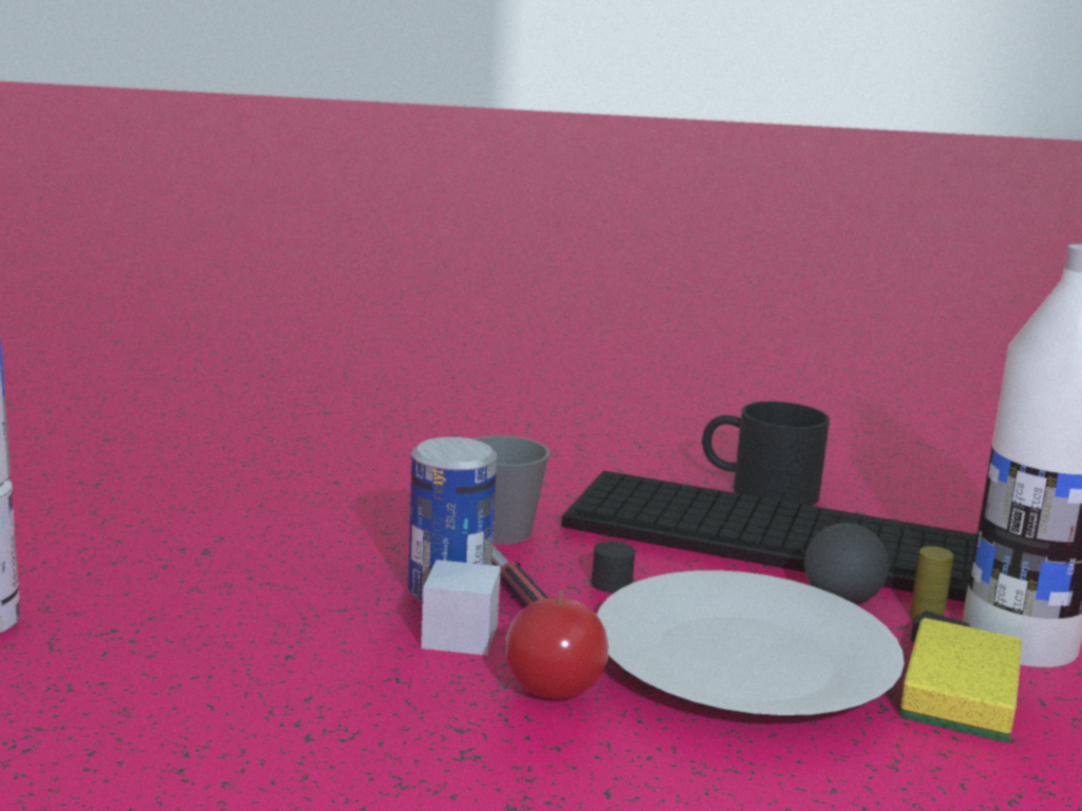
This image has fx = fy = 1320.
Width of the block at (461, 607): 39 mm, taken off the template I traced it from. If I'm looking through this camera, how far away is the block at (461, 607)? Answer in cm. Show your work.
Actual size ≈ 3.9 cm (from the question)
Edges: (423, 603), (497, 611)
Size in the image = √((497 − 423)² + (611 − 603)²) = 74 px
Distance = focal length × actual size / size in the image = 1320 × 3.9 / 74 = 69.6 cm
